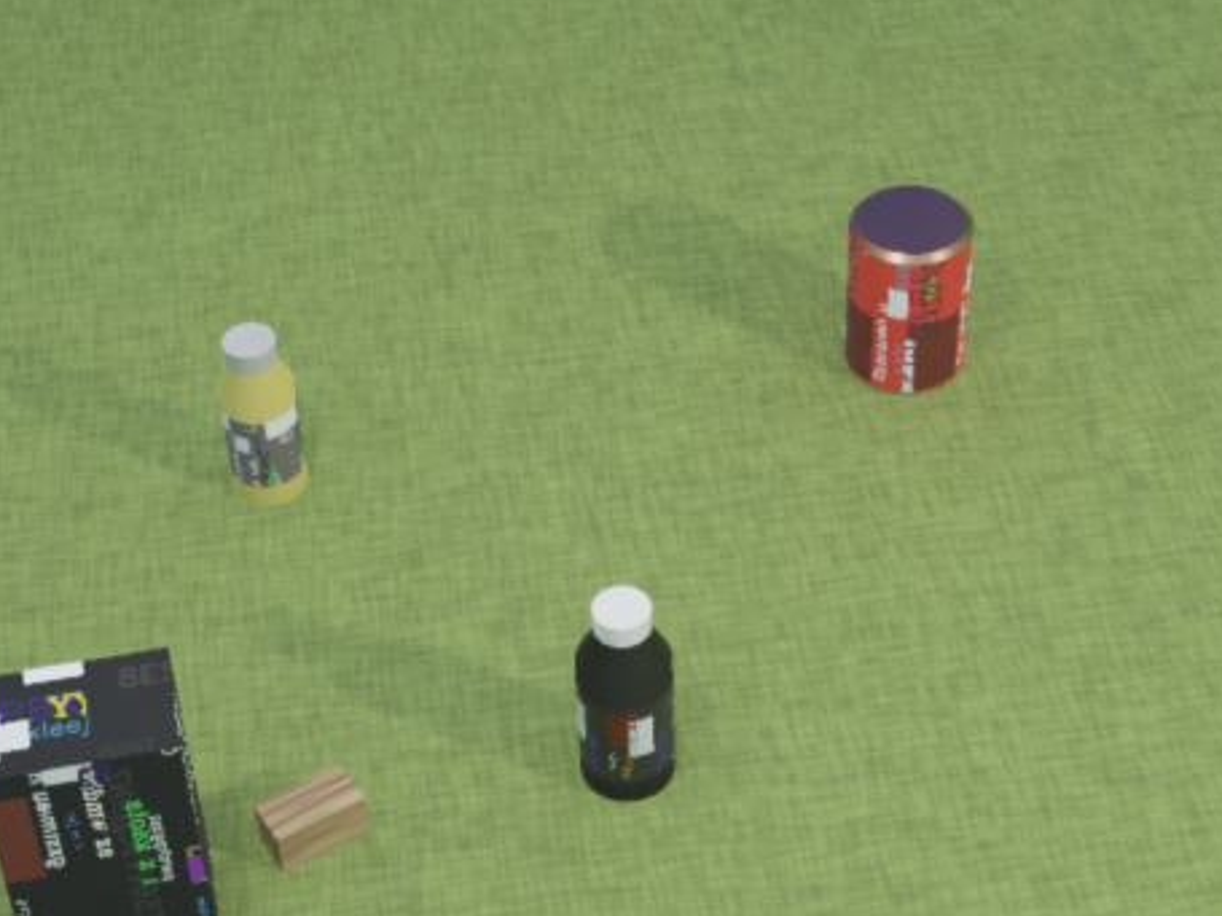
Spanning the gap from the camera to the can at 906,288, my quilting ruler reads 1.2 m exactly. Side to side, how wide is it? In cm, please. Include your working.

Depth ≈ 120.0 cm (as stated)
Endpoints: (848, 286), (968, 293)
Apparent size = √((968 - 848)² + (293 - 286)²) = 120 px
Focal length ≈ 2790 px
Physical size = depth × apparent size / focal length = 120.0 × 120 / 2790 = 5.2 cm
